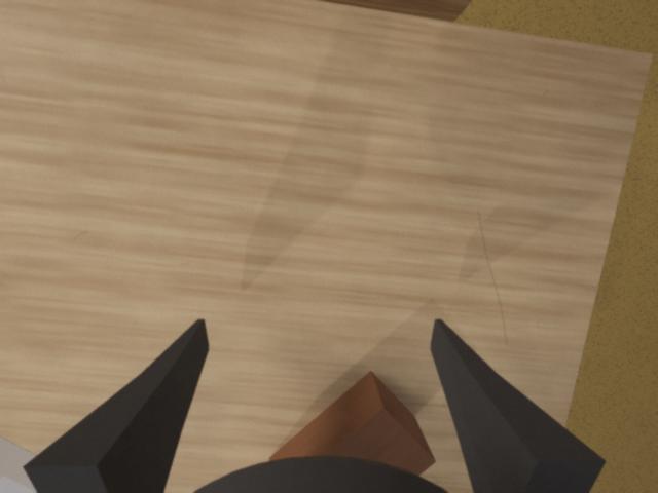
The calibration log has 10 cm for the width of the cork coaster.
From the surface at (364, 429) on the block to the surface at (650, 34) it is 118 cm.
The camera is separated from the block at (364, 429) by 15 cm.
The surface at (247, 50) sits 16 cm from the camera.
